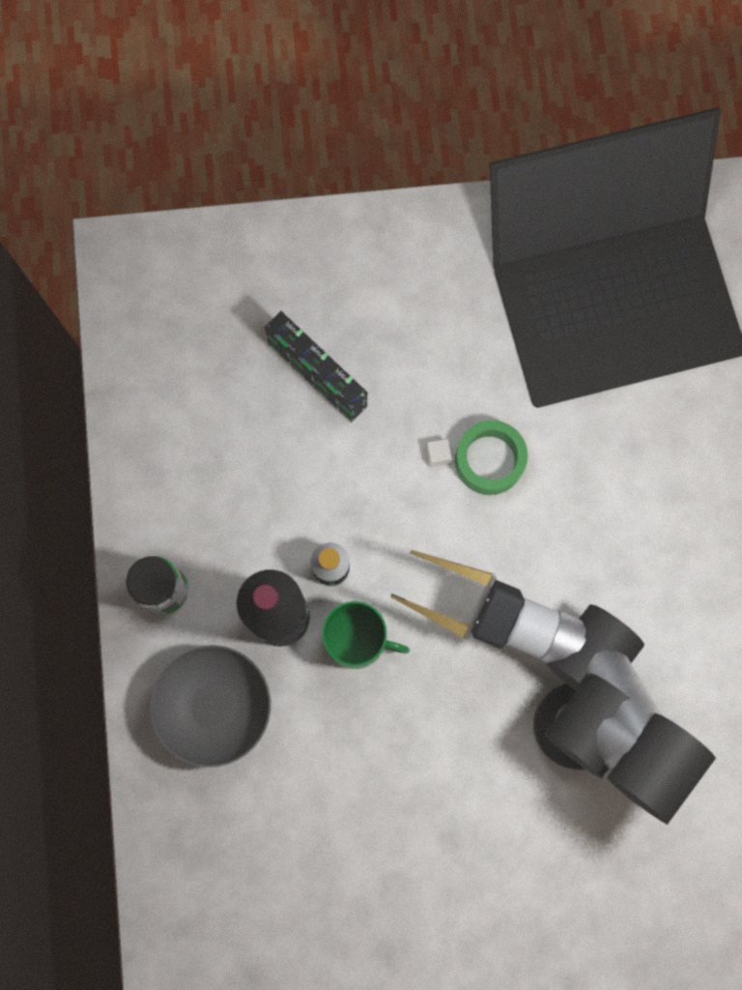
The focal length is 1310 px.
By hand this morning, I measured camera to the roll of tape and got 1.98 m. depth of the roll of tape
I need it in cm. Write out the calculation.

Distance from the camera ~ 198.0 cm (as stated)
There's nothing to calculate: the depth is 198.0 cm.
